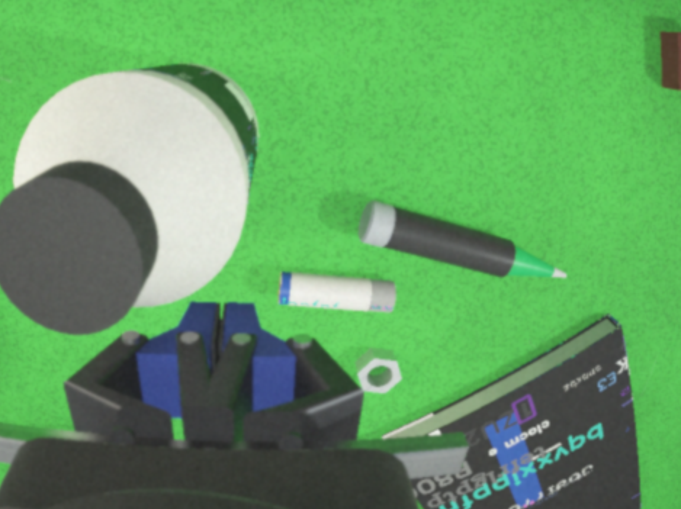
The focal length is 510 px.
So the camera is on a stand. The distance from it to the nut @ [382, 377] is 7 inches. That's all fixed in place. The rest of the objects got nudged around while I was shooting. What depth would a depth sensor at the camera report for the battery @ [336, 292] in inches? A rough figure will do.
Around 6 inches.
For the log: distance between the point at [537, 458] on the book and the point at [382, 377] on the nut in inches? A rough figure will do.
Around 3 inches.
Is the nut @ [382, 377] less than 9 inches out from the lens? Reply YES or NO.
YES.
